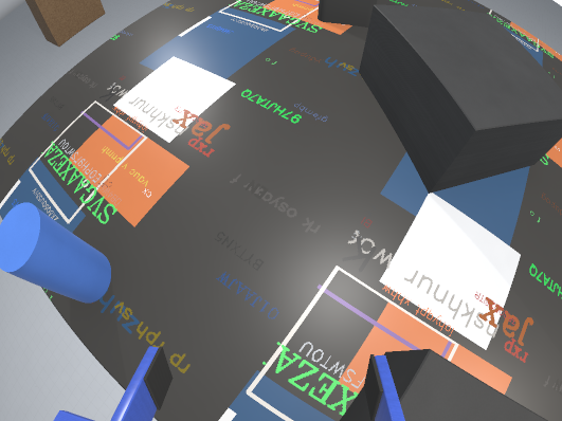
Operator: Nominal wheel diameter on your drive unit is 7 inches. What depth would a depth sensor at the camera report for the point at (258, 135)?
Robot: 10.5 inches
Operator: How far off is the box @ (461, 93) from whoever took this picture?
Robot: 7 inches
